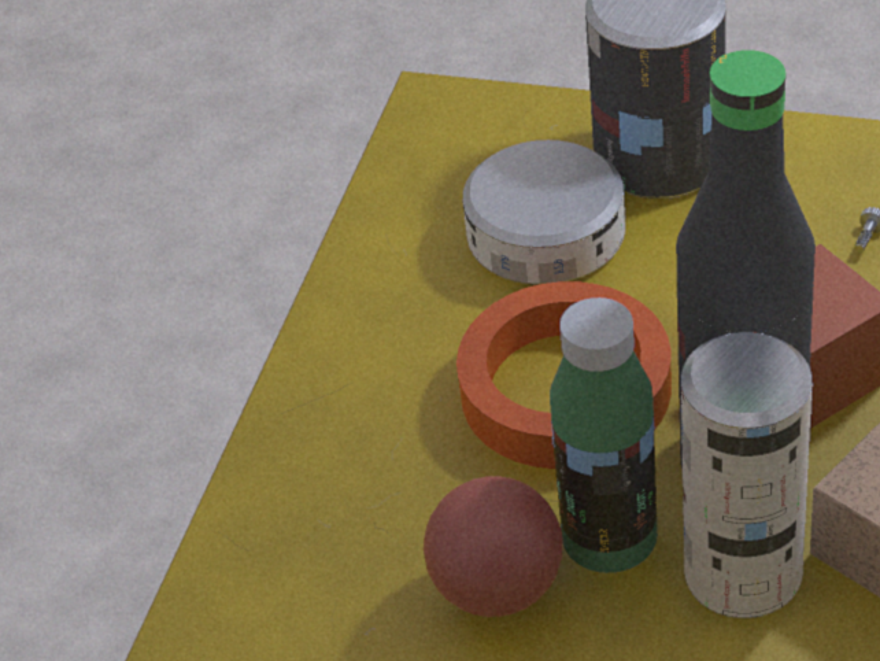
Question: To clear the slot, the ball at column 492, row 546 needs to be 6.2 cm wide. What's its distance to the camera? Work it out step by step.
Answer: Actual size ≈ 6.0 cm
Edges: (443, 595), (542, 496)
Size in the image = √((542 - 443)² + (595 - 496)²) = 140 px
Focal length ≈ 1920 px
Depth = focal length × actual size / size in the image = 1920 × 6.0 / 140 = 82.3 cm
